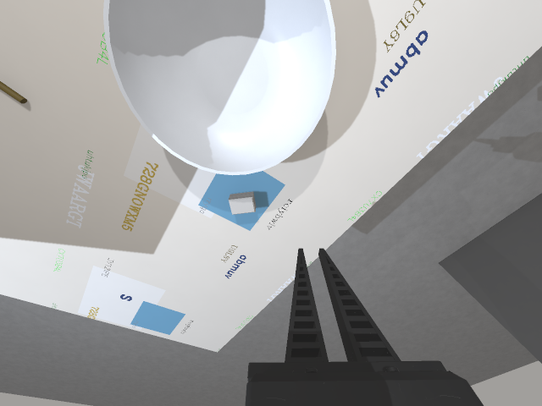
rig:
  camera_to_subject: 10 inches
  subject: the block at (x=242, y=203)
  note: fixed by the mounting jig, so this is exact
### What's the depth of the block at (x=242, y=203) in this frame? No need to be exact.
10 inches

